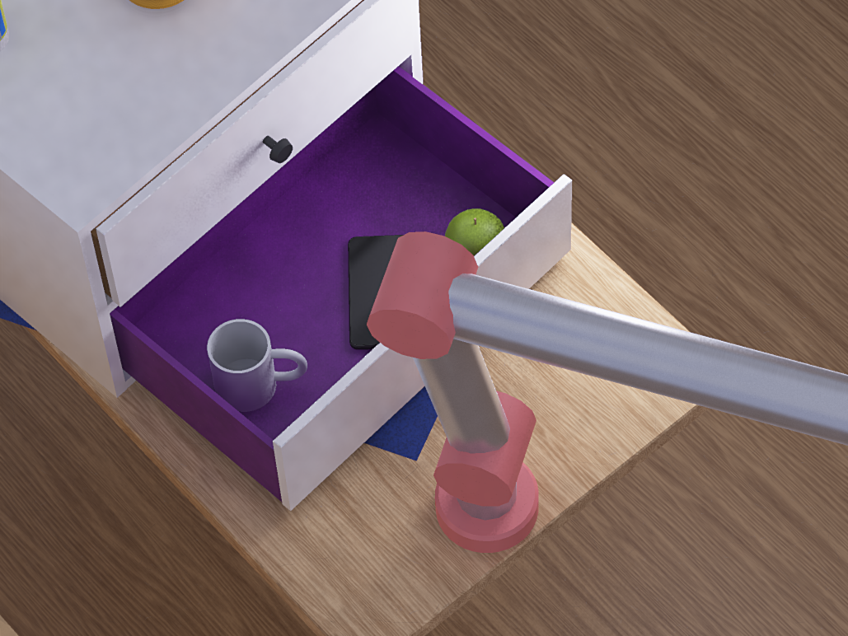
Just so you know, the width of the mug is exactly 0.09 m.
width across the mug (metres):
0.09
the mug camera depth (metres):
3.3
